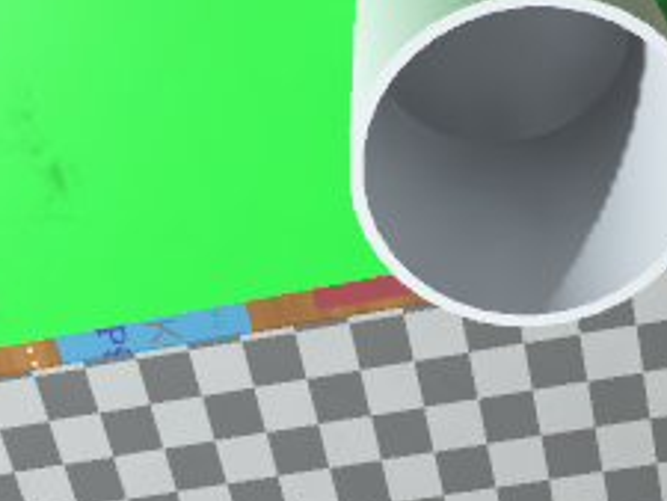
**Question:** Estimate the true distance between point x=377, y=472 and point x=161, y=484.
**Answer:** Approximately 21 cm.

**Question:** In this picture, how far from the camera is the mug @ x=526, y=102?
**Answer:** Approximately 46 cm.

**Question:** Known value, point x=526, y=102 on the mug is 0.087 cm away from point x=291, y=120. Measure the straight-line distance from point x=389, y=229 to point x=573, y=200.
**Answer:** Approximately 7 cm.

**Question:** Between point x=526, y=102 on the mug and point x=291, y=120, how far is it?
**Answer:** I think there's been a mix-up: it looks like 7 cm, not 0.087 cm.

